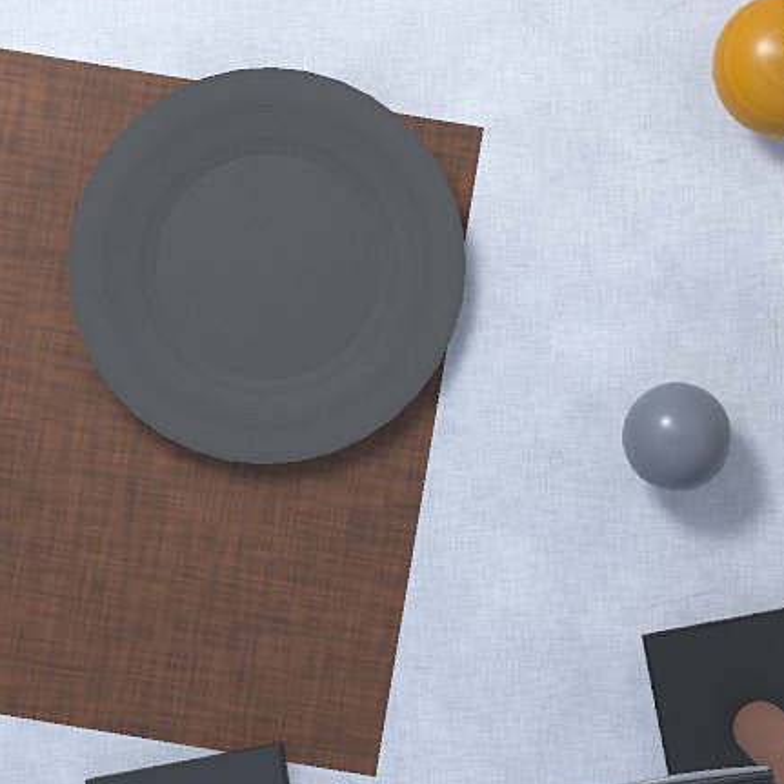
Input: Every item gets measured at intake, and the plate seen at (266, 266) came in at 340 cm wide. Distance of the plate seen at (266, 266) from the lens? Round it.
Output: 140 cm.
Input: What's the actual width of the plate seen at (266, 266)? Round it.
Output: 340 cm can't be right. It looks like about 22 cm.
